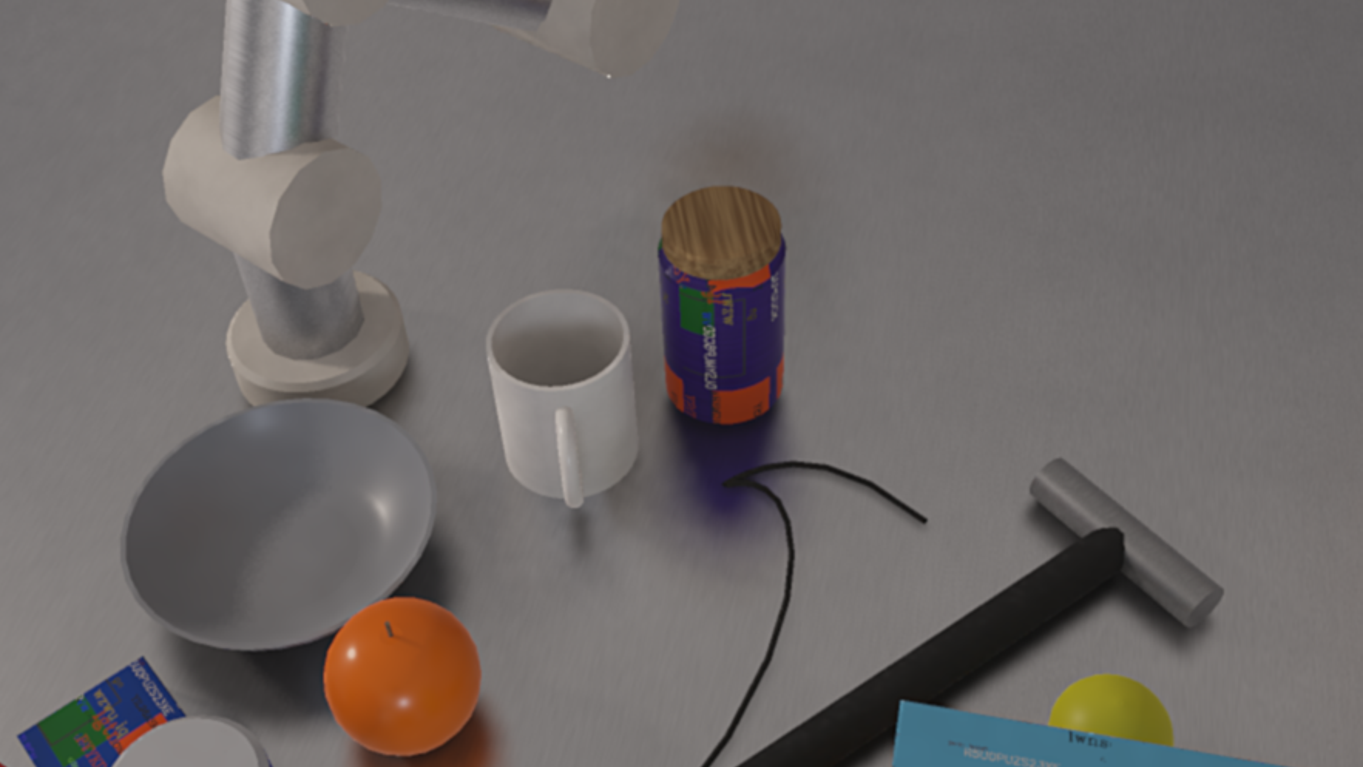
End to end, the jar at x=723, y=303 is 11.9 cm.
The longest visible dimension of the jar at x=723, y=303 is 11.9 cm.
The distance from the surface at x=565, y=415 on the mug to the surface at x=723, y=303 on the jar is 9 cm.
